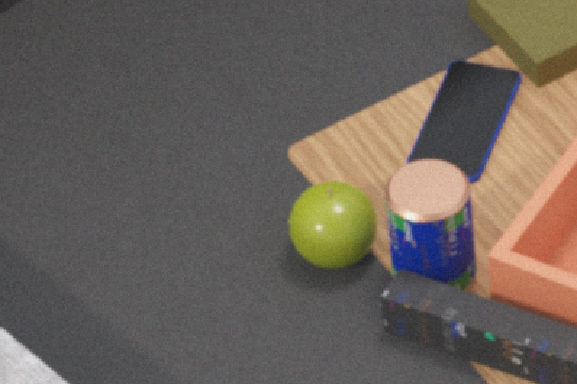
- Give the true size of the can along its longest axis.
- Estimated 10 centimeters.
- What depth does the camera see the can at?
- Depth: 383 centimeters.
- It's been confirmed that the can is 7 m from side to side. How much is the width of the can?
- It looks closer to 7 centimeters, so I'd double-check that 7 m.
